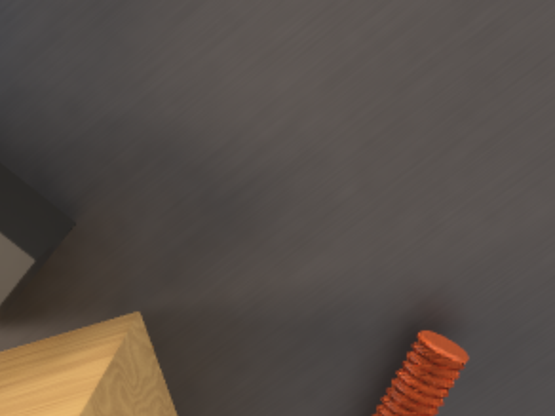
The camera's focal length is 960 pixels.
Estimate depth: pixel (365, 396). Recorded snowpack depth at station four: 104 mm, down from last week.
179 mm.
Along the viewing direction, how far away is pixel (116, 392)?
150 mm.
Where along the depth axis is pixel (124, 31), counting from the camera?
168 mm.
